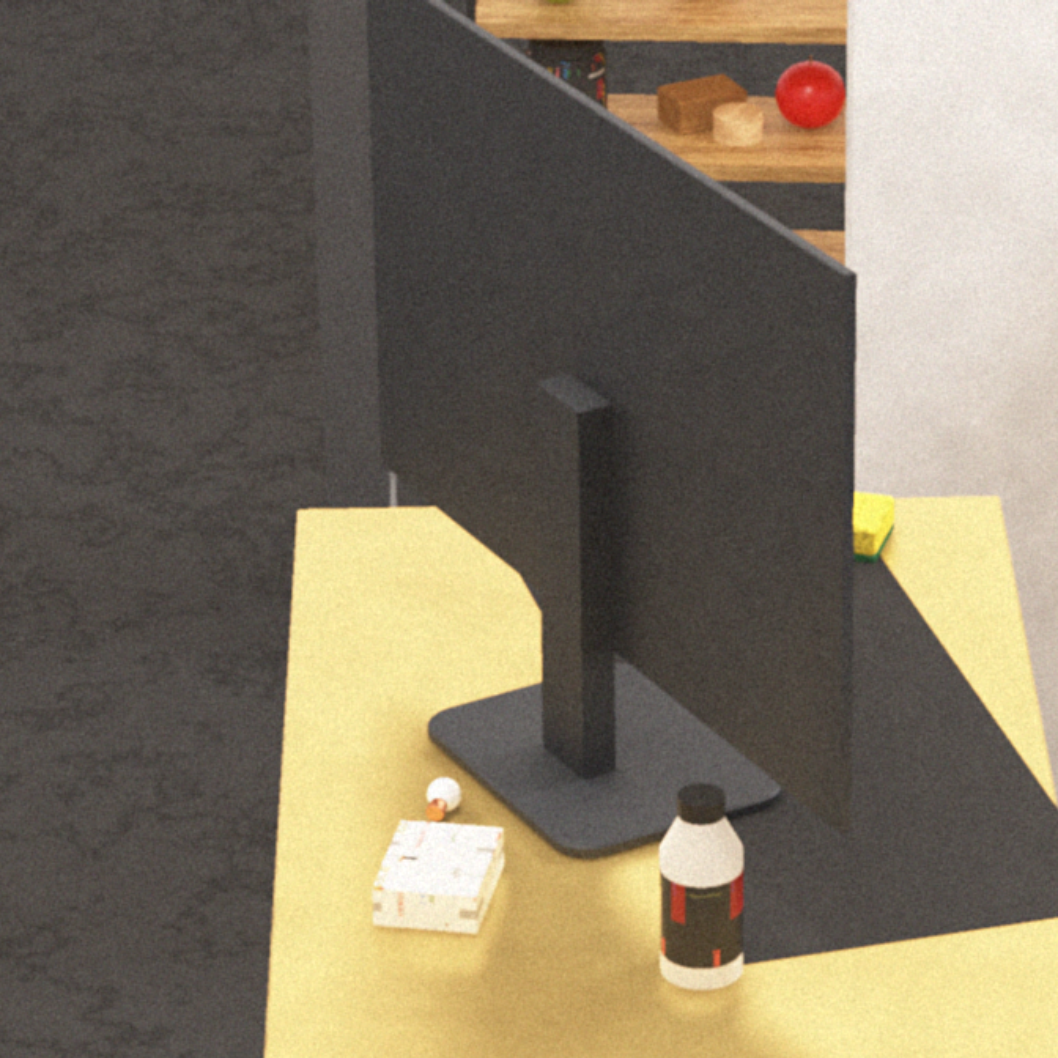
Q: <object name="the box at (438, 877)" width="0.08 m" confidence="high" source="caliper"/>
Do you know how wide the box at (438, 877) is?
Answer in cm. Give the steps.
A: Real size = 8.0 cm (from the question)
No estimate is needed, so the answer is 8.0 cm.
